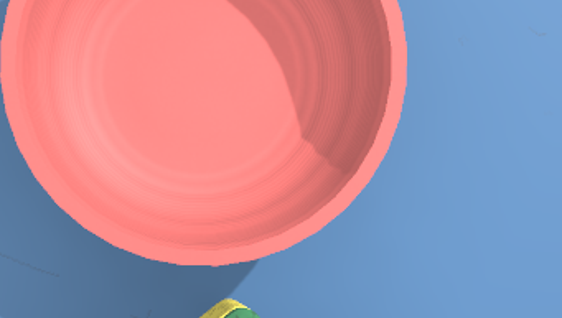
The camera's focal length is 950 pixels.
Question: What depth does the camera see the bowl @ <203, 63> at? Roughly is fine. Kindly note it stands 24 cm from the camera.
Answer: 24 cm, as you mentioned.

